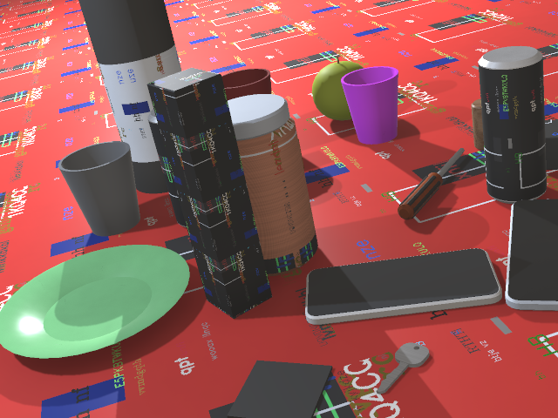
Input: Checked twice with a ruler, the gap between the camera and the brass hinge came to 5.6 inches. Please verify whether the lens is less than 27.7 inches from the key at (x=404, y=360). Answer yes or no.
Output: yes
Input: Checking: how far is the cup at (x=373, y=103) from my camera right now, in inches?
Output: 32.6 inches
